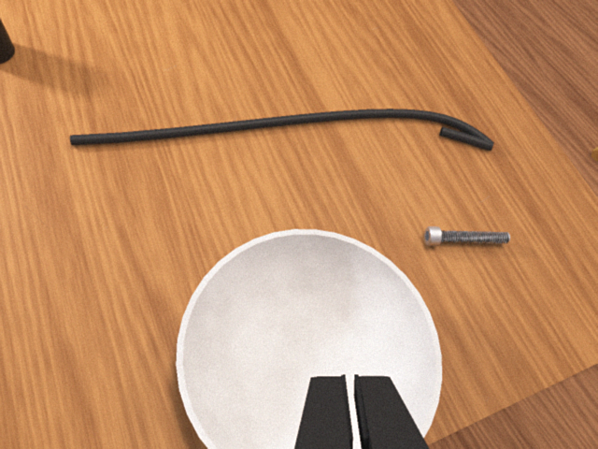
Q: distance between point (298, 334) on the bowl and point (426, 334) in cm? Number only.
7
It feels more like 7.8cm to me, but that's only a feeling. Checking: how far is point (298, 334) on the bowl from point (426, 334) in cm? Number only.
7
